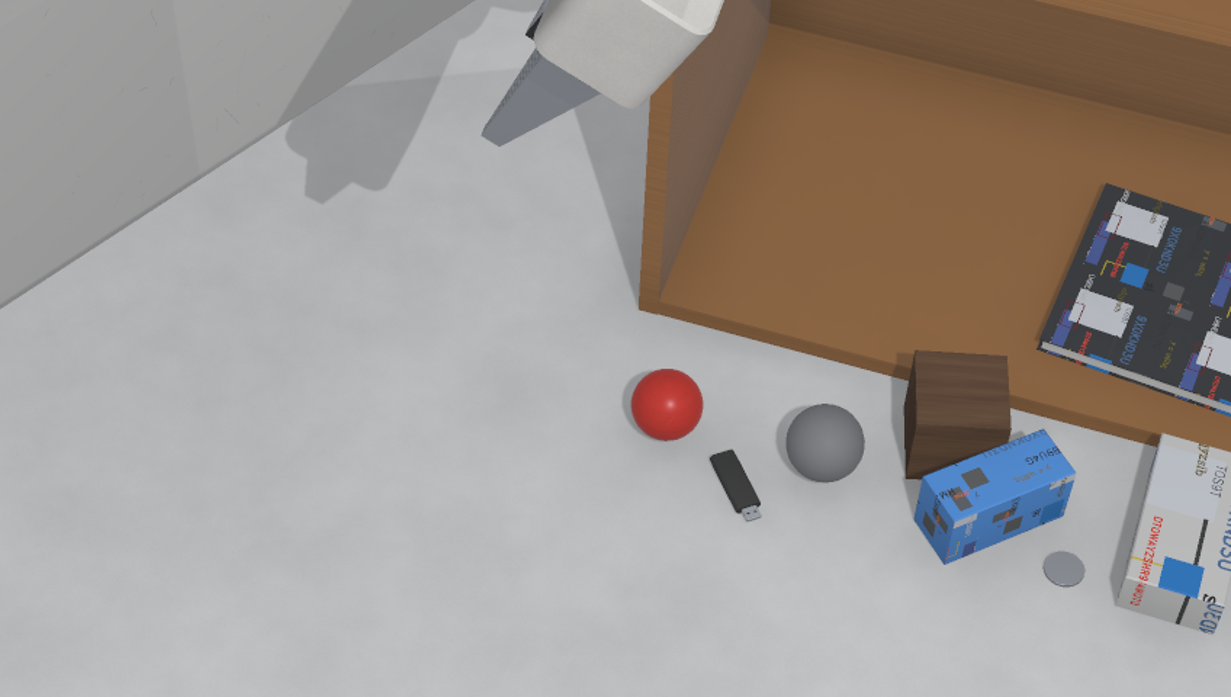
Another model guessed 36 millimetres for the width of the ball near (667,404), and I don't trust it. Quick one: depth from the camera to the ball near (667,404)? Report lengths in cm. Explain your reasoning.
True size: about 3.6 cm
Edges: (632, 405), (703, 405)
Size in the image = 703 - 632 = 71 px
Focal length: about 2390 px
Depth = focal length * true size / size in the image = 2390 * 3.6 / 71 = 121.2 cm
